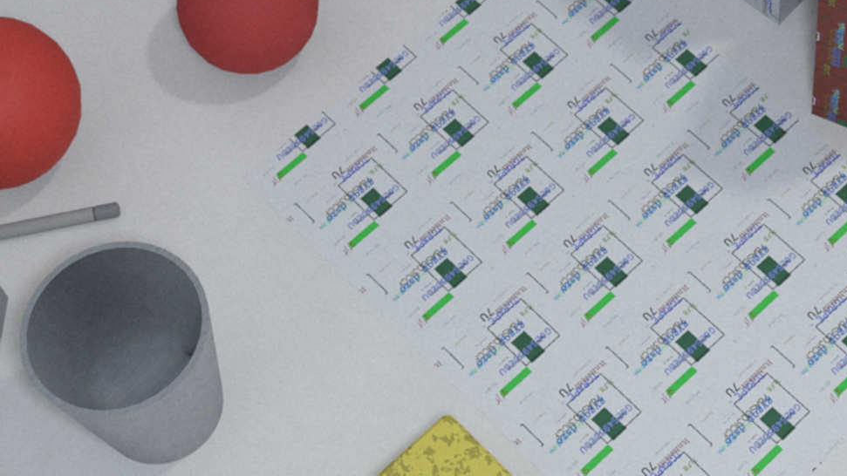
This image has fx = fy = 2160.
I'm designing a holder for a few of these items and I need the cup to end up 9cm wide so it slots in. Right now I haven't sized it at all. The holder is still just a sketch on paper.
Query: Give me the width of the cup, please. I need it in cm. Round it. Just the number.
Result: 10
